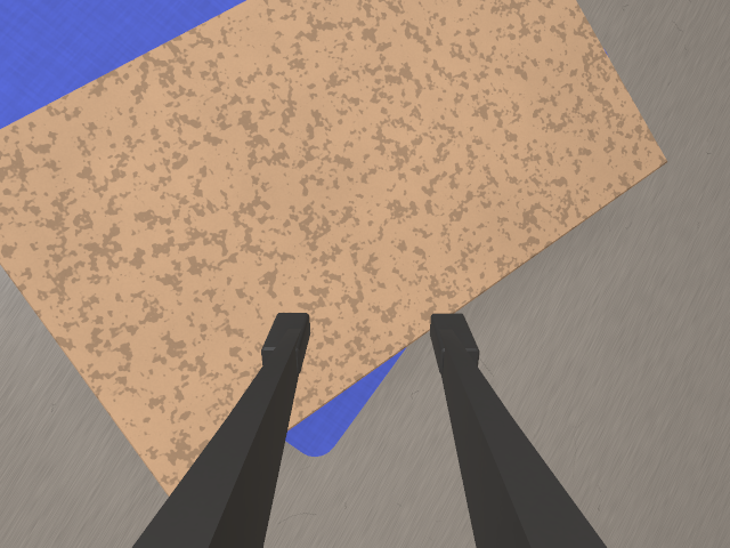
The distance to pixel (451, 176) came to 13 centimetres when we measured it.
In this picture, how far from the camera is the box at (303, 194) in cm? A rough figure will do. 12 centimetres.
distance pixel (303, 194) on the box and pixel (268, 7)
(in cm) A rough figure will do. 6 centimetres.
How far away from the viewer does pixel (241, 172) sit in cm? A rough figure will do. 12 centimetres.
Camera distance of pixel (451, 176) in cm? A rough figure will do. 13 centimetres.
